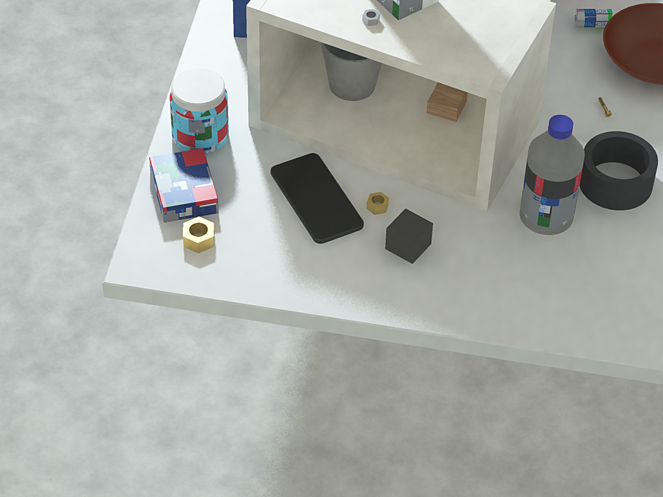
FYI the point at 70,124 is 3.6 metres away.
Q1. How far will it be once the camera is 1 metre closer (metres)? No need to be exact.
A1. 2.6

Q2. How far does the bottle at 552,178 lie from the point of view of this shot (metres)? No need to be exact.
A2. 2.3

